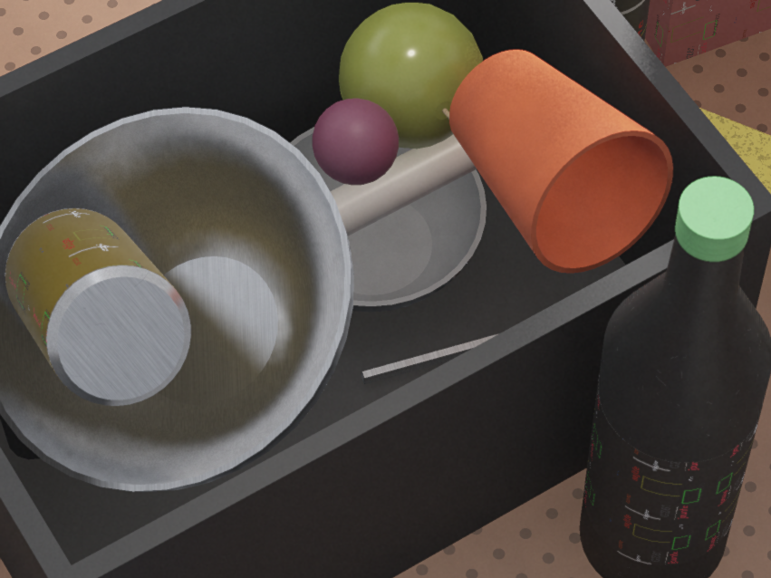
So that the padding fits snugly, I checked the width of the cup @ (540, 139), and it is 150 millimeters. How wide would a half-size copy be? 75 millimeters
